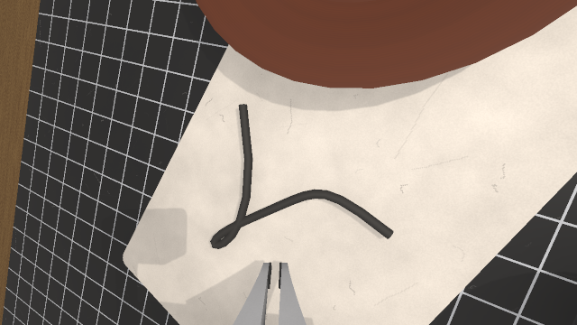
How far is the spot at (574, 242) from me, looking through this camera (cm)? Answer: Maybe 11.3cm.
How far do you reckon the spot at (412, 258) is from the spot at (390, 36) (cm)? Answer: About 12.1cm apart.
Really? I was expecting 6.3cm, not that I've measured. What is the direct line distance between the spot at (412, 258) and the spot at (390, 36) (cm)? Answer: roughly 12.1cm
